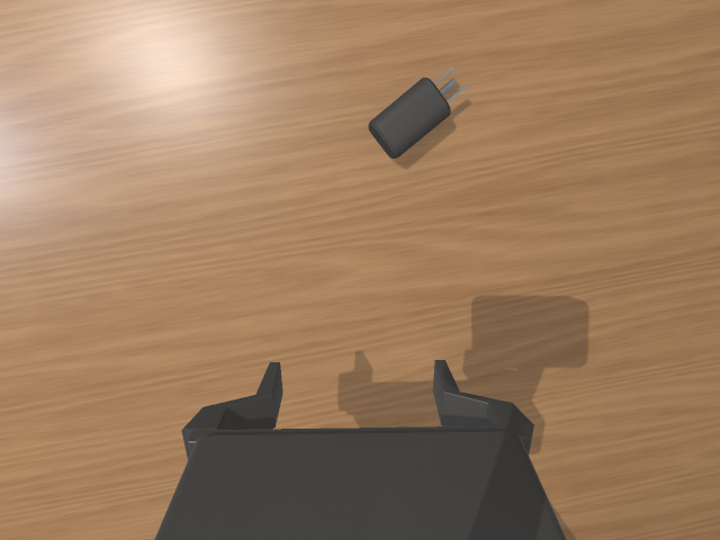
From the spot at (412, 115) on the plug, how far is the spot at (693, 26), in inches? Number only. 7.8
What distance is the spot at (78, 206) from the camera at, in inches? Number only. 11.3
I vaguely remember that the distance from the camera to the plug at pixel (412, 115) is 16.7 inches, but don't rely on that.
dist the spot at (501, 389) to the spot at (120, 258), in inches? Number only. 10.9
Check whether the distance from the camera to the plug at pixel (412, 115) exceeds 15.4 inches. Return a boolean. False
